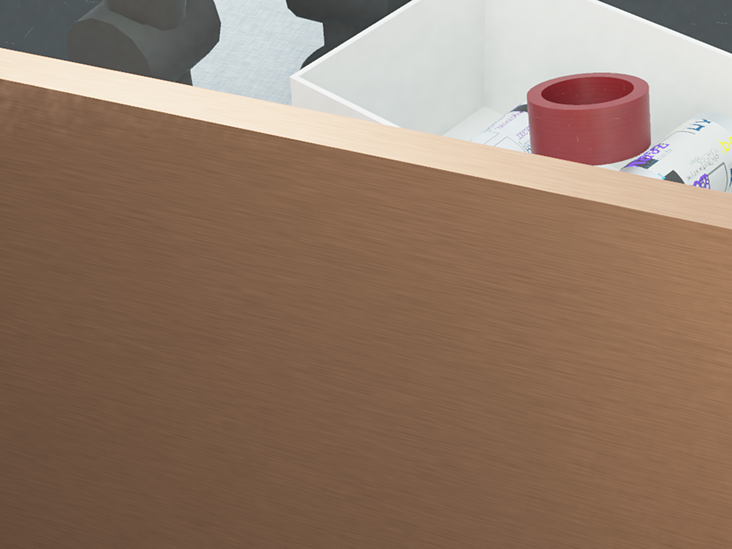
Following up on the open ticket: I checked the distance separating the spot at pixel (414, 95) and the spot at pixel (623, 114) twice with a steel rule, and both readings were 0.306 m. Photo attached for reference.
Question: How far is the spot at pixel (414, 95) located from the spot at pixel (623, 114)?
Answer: 0.306 m

